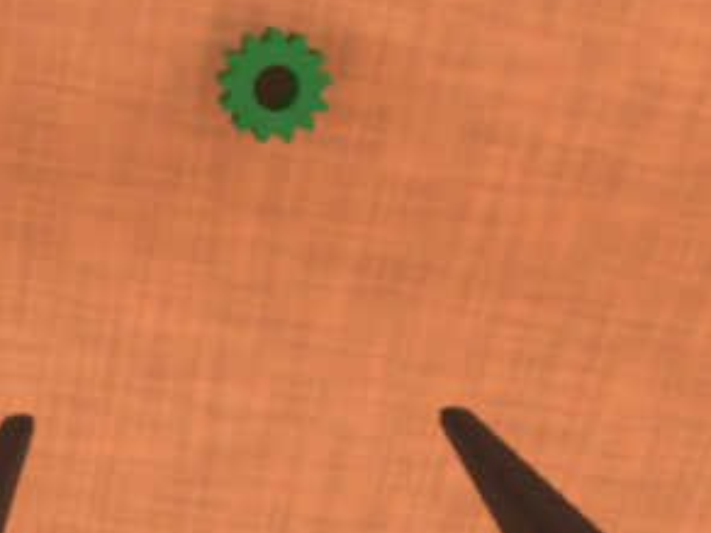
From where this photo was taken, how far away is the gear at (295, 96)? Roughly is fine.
9 inches.

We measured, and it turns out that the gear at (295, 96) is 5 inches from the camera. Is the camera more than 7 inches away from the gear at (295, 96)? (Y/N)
N.

